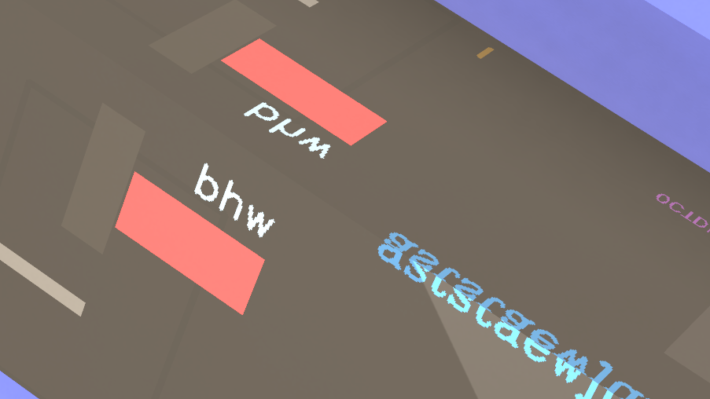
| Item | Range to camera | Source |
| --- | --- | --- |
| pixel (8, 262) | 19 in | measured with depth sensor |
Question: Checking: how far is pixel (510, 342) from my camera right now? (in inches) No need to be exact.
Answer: around 17 in

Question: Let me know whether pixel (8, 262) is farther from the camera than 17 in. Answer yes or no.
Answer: yes

